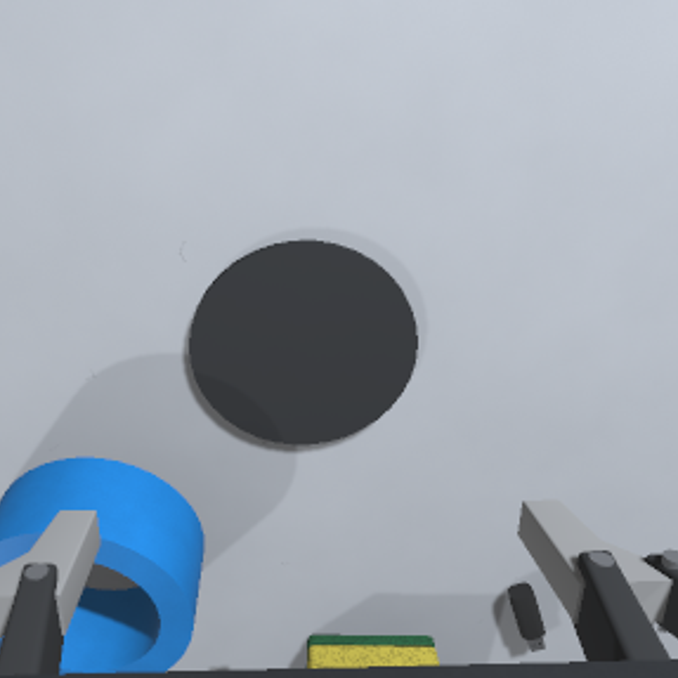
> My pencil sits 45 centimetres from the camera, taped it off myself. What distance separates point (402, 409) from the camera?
about 28.2 centimetres
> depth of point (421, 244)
about 24.7 centimetres
